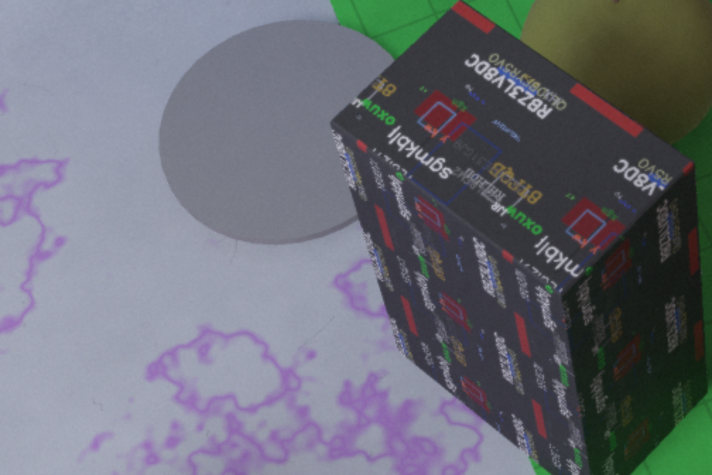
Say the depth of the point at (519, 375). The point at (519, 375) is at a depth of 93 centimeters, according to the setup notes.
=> 93 centimeters
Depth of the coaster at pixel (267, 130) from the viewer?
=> 110.8 centimeters
